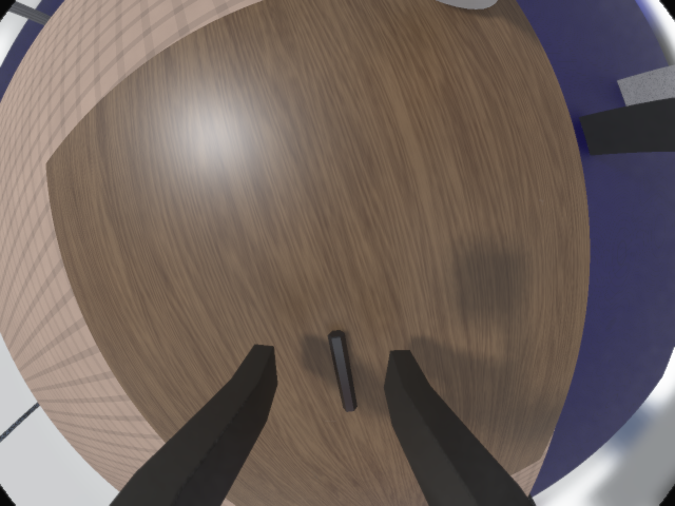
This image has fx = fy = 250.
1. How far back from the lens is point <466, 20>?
Somewhere near 95 mm.
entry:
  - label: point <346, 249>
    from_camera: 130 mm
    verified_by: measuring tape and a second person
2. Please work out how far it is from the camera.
The camera is 130 mm from point <346, 249>.
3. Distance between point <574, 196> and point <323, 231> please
Straight line: 175 mm.
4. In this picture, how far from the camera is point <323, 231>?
128 mm.
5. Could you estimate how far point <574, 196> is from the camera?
It's 120 mm away.
